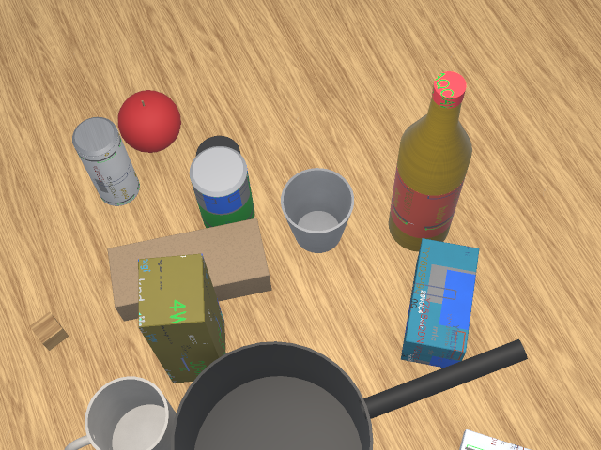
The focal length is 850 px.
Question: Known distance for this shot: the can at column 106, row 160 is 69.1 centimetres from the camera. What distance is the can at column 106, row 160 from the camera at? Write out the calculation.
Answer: Depth = 69.1 cm (as stated)
So the depth is 69.1 cm.
